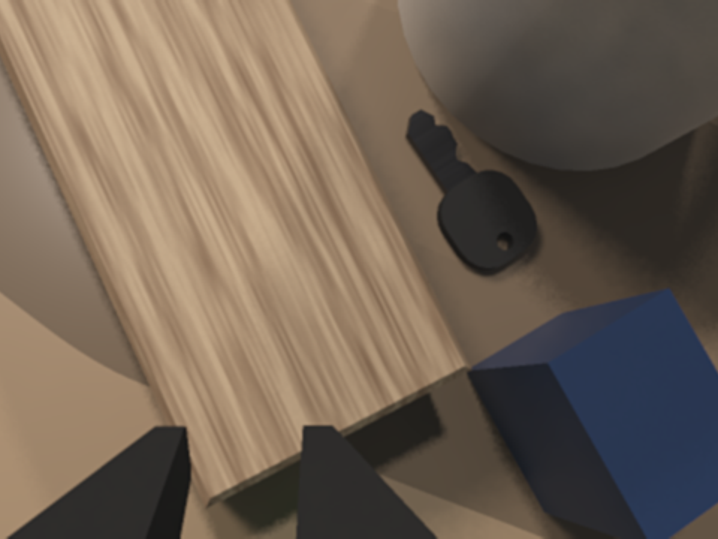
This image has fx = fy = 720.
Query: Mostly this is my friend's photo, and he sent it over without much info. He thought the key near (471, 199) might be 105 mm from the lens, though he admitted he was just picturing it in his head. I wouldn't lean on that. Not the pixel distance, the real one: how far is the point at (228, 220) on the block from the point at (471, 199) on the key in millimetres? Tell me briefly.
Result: About 61 mm apart.
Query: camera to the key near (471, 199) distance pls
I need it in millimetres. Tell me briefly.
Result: The key near (471, 199) sits about 159 mm away.
